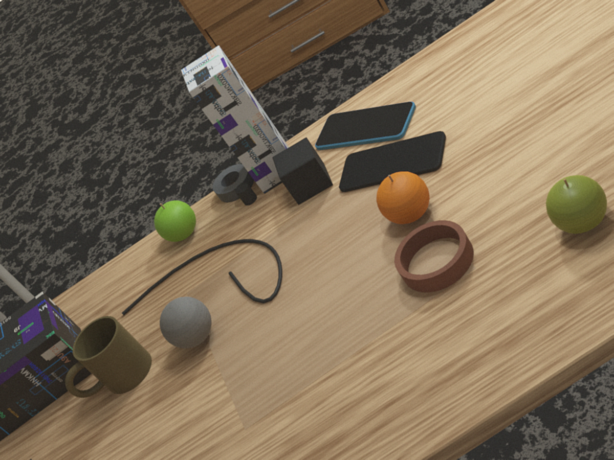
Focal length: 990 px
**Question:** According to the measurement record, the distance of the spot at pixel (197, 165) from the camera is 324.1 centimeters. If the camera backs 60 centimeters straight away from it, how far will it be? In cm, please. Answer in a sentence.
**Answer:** It works out to 384.1 centimeters.

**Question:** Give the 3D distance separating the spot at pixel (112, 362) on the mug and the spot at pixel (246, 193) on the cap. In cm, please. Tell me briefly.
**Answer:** 32.3 centimeters

